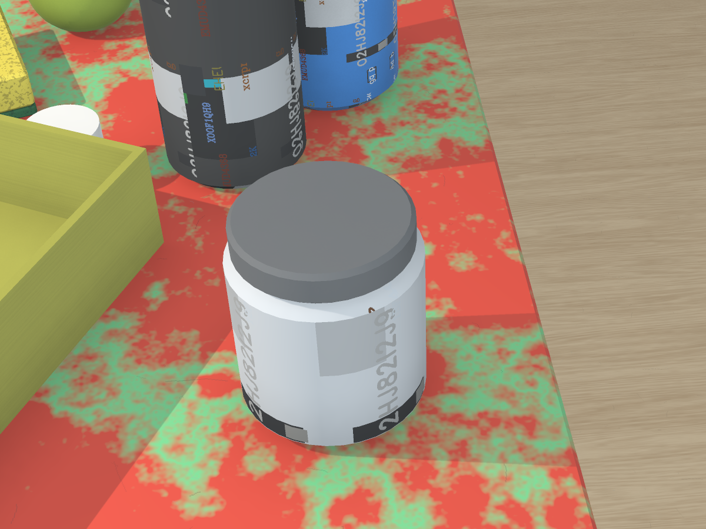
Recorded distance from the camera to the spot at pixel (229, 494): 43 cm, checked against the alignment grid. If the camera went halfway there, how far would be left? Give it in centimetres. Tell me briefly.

That comes to 21.5 cm.

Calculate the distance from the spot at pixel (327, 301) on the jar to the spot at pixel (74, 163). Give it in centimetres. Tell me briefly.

It comes to 18 cm.

